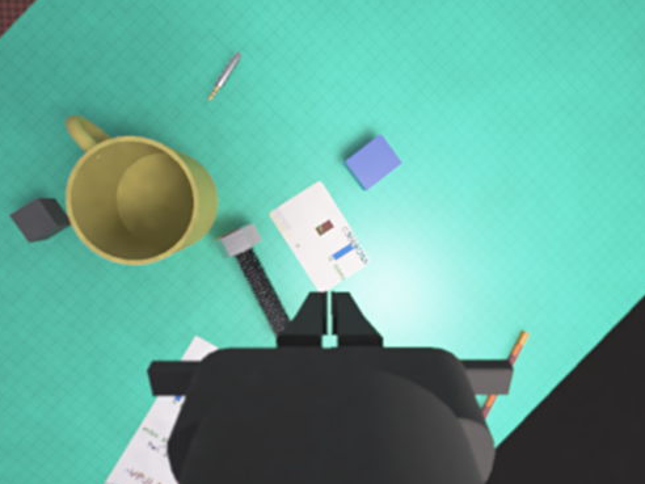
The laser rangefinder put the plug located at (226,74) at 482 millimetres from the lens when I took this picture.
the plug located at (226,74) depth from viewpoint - 482 millimetres
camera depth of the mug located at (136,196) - 493 millimetres
